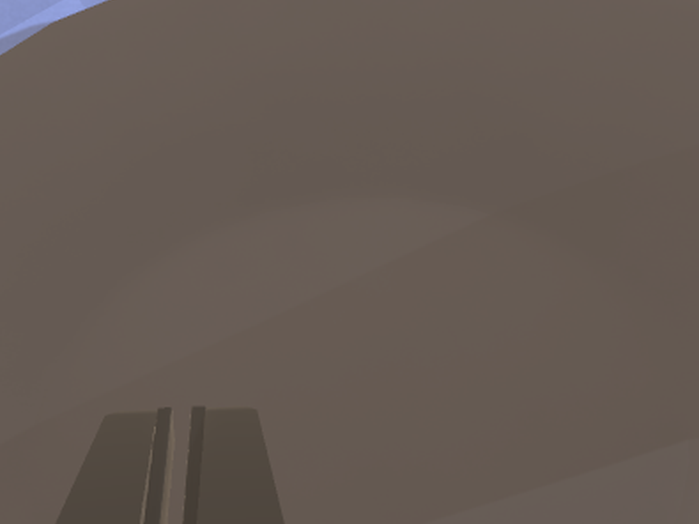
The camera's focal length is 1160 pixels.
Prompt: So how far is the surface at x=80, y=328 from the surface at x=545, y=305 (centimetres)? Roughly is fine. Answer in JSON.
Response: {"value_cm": 9}

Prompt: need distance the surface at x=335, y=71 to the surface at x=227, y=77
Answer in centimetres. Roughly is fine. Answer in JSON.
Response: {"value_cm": 2}

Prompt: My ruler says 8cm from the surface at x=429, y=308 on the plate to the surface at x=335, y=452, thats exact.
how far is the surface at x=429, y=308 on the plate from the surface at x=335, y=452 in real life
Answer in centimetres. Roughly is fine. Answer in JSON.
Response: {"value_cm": 8}

